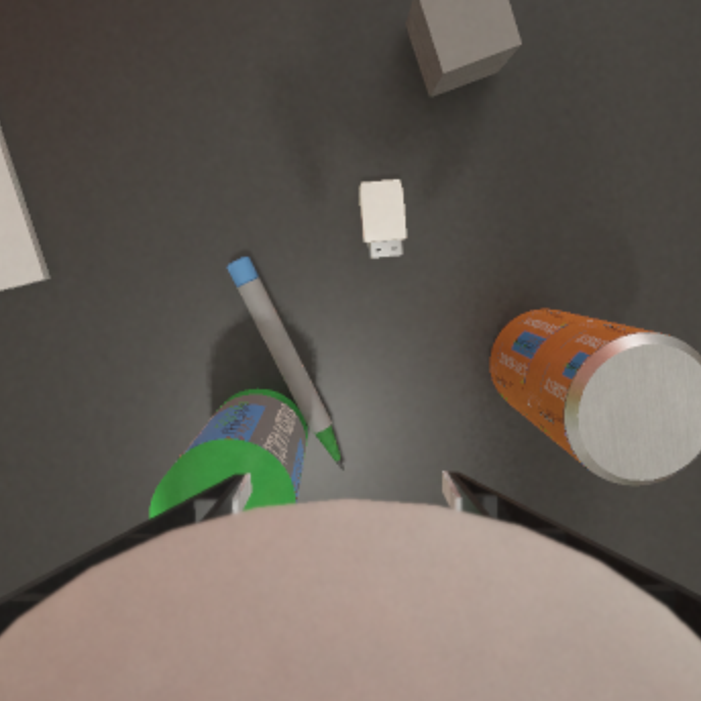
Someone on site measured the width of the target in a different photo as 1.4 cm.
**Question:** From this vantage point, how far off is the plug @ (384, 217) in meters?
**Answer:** 0.319 meters

